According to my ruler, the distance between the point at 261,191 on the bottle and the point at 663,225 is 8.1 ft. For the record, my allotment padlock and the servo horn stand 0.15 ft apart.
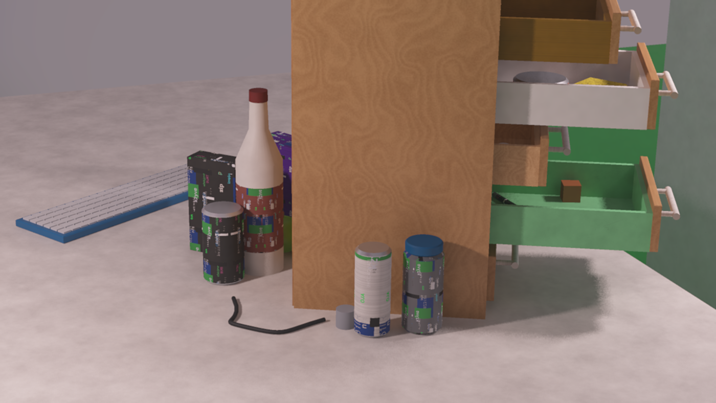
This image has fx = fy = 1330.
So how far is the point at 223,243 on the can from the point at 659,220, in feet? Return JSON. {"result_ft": 2.2}
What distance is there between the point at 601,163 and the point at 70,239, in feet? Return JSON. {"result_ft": 3}
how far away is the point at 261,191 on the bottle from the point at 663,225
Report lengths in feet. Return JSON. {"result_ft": 8.1}
